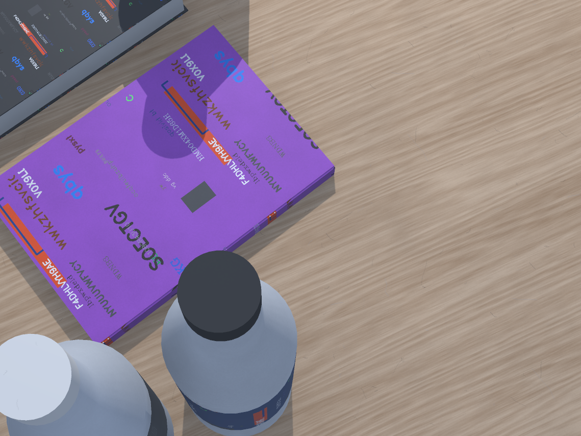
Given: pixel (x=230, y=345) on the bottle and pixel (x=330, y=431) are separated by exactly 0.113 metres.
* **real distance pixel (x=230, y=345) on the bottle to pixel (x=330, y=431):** 0.113 metres
